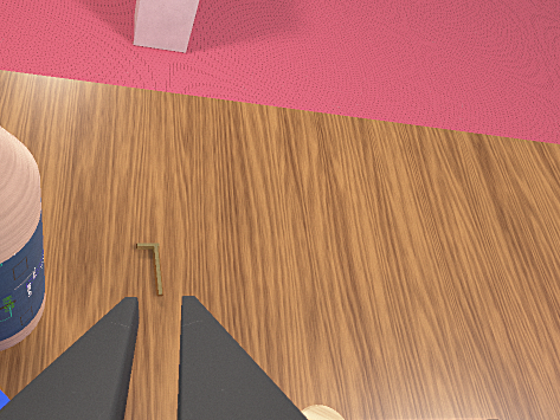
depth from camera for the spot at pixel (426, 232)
16.4 inches
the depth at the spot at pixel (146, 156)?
14.5 inches
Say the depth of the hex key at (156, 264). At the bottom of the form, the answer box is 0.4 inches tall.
12.7 inches
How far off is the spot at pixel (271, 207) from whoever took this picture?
15 inches
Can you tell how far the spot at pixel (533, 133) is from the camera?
75.1 inches
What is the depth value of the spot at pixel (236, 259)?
13.7 inches
